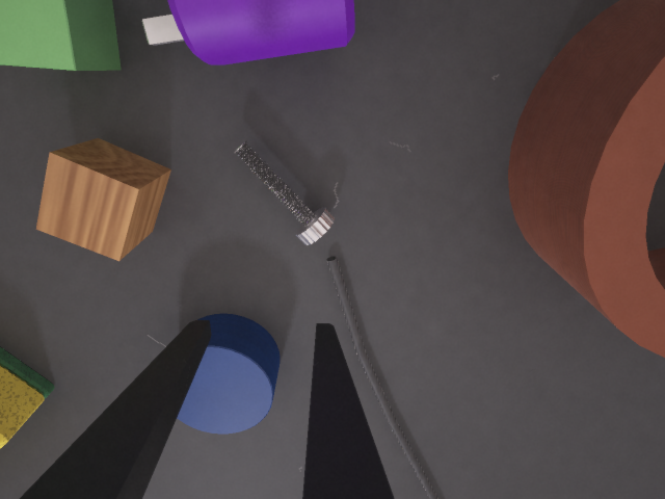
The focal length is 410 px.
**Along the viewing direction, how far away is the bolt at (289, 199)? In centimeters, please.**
13.8

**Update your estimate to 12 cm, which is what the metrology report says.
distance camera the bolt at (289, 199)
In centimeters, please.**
12

